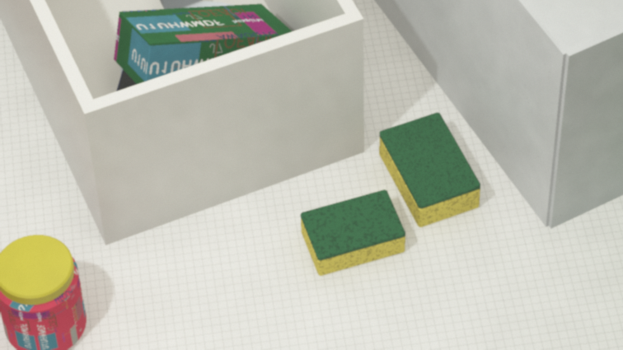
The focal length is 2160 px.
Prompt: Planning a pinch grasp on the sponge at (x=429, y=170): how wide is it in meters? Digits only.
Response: 0.08

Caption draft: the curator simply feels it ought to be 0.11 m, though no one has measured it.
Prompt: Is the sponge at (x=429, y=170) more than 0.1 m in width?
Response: no

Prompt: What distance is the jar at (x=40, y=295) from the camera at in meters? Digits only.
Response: 2.12

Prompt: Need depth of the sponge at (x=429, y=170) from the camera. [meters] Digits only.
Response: 2.31

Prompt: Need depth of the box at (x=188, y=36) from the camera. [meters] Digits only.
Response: 2.31

